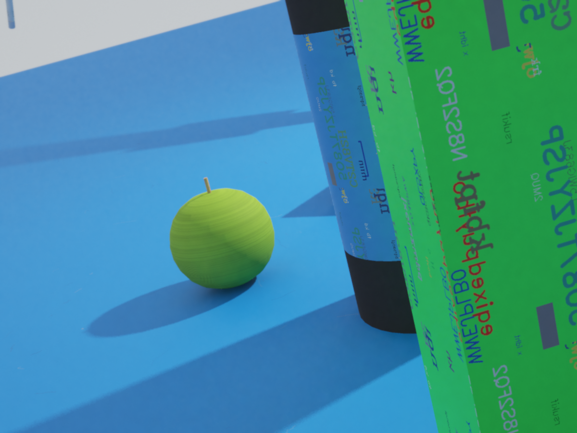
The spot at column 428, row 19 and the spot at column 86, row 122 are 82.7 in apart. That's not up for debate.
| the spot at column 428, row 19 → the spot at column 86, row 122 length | 82.7 in |
